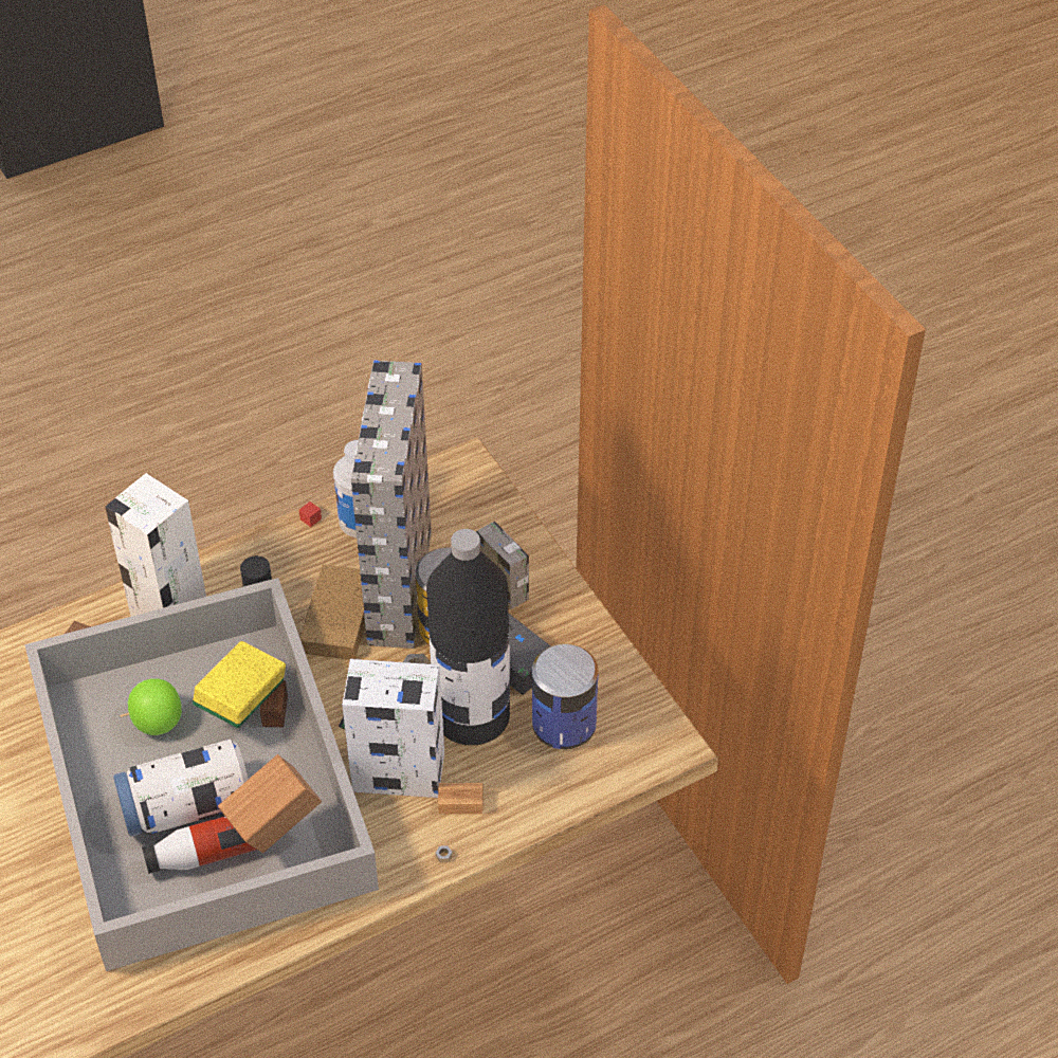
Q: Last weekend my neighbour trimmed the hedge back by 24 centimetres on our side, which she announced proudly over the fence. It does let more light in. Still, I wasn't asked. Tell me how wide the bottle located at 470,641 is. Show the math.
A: Depth ≈ 225.6 cm
Endpoints: (430, 639), (508, 635)
Size in the image = √((508 - 430)² + (639 - 635)²) = 78 px
Focal length ≈ 2080 px
Actual size = depth · size in the image / focal length = 225.6 · 78 / 2080 = 8.5 cm
